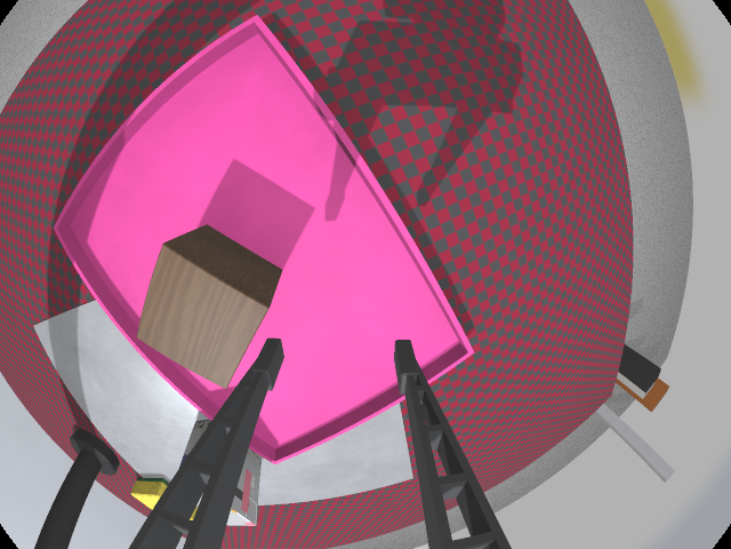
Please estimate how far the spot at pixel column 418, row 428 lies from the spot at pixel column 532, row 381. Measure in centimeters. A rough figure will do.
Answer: As the crow flies, the spot at pixel column 418, row 428 to the spot at pixel column 532, row 381 is 31 cm.
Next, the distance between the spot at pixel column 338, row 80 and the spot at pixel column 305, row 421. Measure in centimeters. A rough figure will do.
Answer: In the real scene, the spot at pixel column 338, row 80 and the spot at pixel column 305, row 421 are separated by 29 cm, point to point.
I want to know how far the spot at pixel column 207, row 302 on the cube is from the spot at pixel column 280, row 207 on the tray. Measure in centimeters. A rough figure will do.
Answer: The vector from the spot at pixel column 207, row 302 on the cube to the spot at pixel column 280, row 207 on the tray has a length of 8 cm.
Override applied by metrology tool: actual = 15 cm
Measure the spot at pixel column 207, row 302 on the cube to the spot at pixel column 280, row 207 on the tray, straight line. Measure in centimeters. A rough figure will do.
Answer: Taking depth into account, the spot at pixel column 207, row 302 on the cube and the spot at pixel column 280, row 207 on the tray are 15 cm apart.
